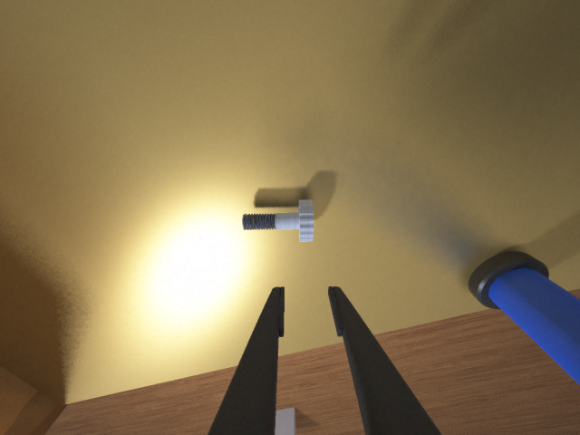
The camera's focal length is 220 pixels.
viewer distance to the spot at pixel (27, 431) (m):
0.42
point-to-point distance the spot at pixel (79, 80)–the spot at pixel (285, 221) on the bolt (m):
0.25
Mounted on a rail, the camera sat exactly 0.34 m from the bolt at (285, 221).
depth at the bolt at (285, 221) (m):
0.34
